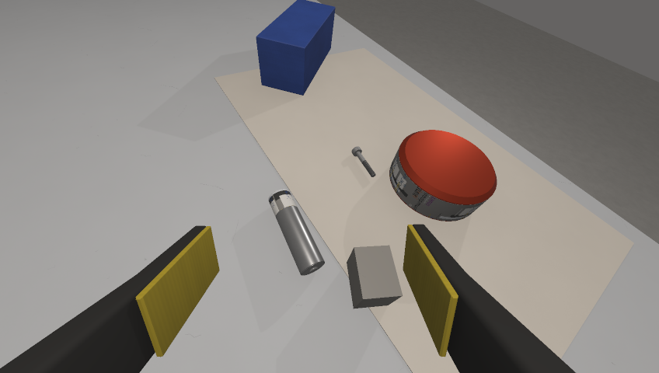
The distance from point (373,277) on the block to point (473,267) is 9.5 cm.
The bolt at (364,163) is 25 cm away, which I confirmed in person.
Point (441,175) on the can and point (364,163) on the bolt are 7.5 cm apart.
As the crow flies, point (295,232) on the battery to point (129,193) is 15.2 cm.
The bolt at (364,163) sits 25 cm from the camera.
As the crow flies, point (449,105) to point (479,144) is 8.3 cm.
